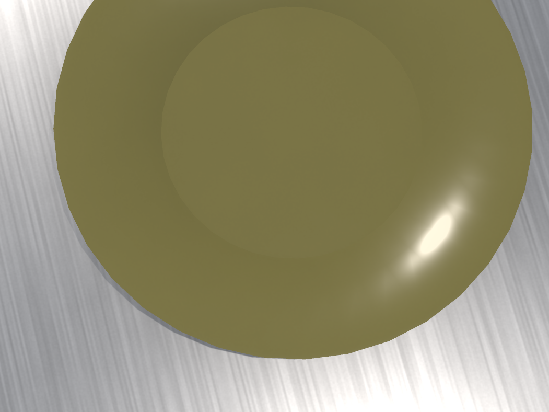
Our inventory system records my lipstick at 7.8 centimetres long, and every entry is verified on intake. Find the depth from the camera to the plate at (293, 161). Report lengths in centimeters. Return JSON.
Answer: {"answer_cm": 42.9}
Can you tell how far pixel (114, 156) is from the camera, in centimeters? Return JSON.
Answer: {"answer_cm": 42.1}
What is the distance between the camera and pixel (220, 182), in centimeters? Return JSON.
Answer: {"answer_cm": 42.7}
